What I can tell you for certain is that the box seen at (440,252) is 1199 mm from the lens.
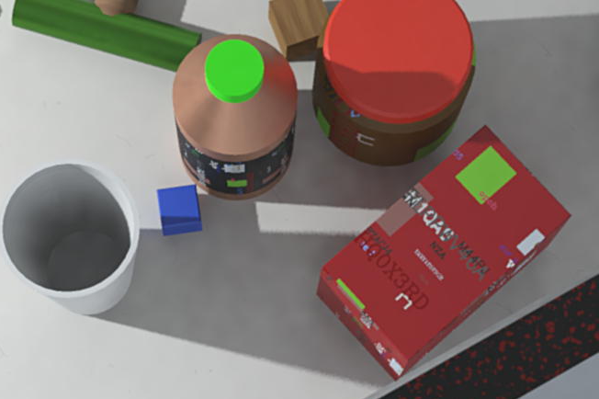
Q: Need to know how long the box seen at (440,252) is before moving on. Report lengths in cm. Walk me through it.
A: Depth ≈ 119.9 cm, as given
Edges: (350, 331), (529, 172)
Size in the image = √((529 - 350)² + (331 - 172)²) = 239 px
Focal length ≈ 1760 px
Real size = depth × size in the image / focal length = 119.9 × 239 / 1760 = 16.3 cm
